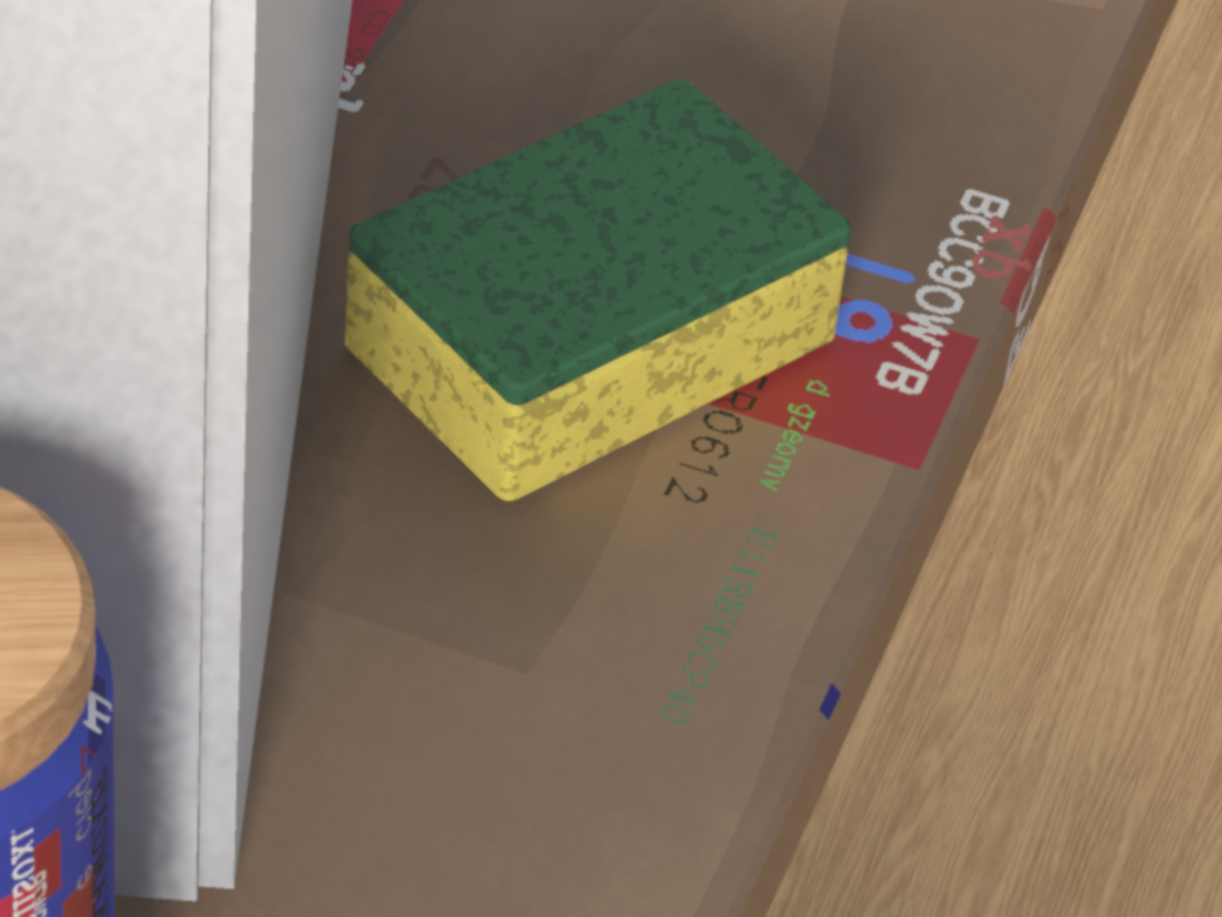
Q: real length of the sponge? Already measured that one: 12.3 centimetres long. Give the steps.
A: Real size ≈ 12.3 cm (your figure)
There's nothing to calculate: the length is 12.3 cm.
